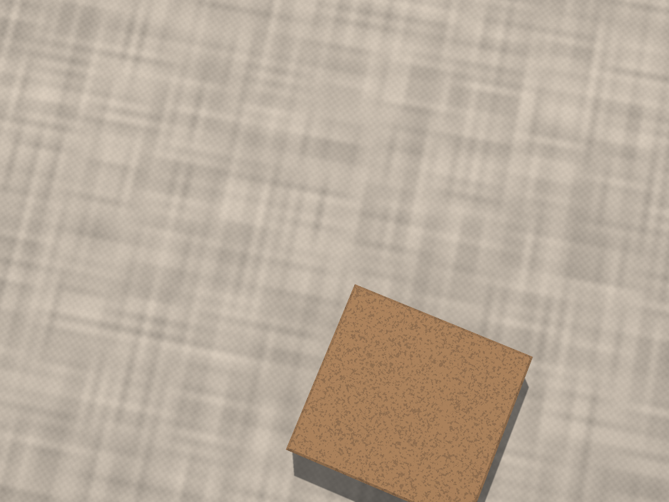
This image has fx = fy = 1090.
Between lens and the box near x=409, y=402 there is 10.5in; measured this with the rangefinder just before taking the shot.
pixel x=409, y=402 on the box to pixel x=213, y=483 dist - 2.4in
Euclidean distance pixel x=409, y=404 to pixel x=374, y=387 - 0.4in
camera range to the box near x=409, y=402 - 10.5in
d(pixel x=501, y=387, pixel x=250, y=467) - 2.8in
